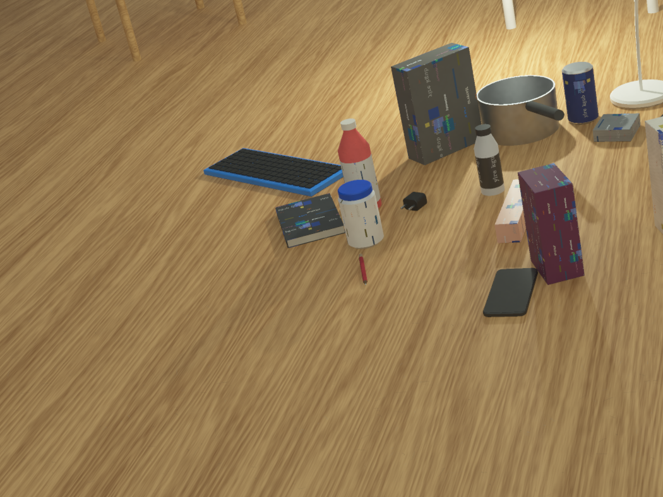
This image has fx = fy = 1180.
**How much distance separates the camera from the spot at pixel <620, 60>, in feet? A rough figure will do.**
9 ft

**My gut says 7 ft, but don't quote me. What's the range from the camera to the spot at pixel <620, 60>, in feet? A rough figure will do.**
9 ft

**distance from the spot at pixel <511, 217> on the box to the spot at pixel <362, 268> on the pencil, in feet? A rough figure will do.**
1 ft

